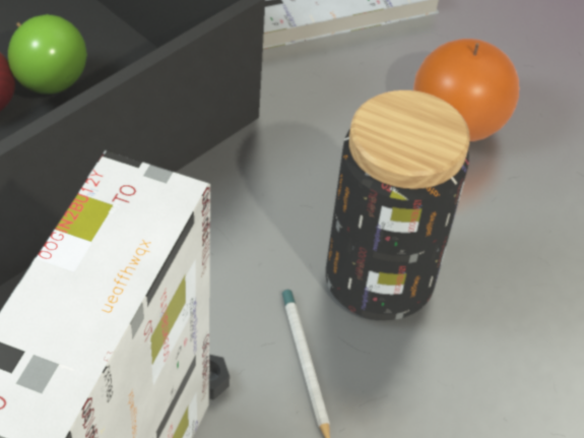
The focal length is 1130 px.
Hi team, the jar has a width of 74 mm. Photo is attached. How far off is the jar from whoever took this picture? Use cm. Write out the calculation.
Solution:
Real size = 7.4 cm (your figure)
Opposite edges: (336, 193), (454, 217)
Apparent size = √((454 - 336)² + (217 - 193)²) = 120 px
Depth = focal length · real size / apparent size = 1130 · 7.4 / 120 = 69.7 cm
